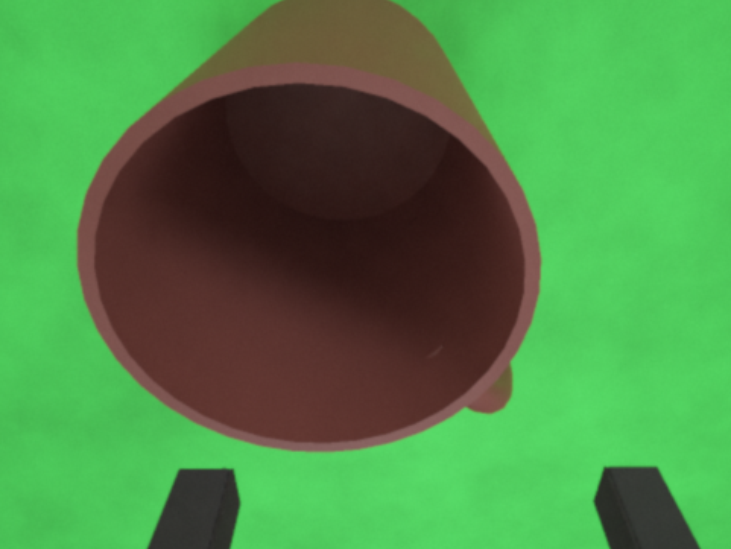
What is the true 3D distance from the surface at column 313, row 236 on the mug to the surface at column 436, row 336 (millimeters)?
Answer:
78mm
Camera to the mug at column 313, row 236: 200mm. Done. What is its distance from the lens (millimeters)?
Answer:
200mm
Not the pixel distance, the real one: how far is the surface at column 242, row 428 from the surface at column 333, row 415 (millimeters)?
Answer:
20mm
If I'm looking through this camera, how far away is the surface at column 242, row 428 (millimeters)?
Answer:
124mm
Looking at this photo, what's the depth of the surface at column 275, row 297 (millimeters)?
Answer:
164mm
